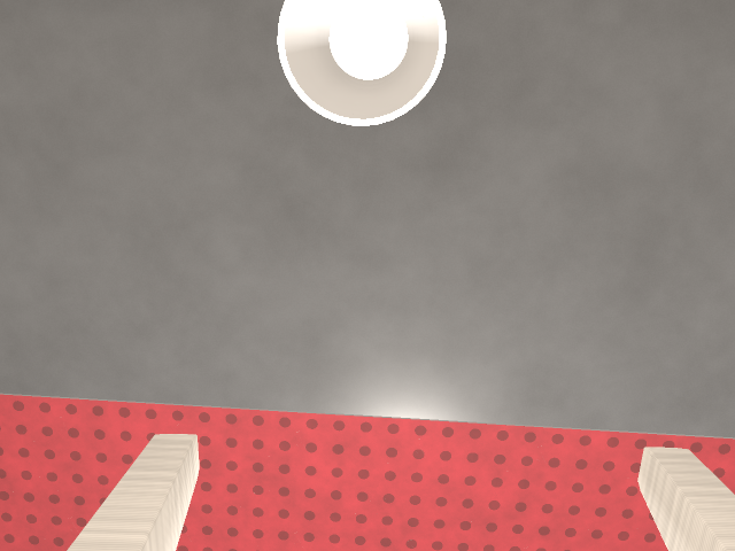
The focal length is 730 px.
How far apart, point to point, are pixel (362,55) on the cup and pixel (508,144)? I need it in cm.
10.2
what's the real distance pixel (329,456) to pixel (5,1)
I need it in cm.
129
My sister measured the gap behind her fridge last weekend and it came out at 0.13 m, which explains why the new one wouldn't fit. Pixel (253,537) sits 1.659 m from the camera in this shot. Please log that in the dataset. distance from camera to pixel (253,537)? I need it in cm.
165.9
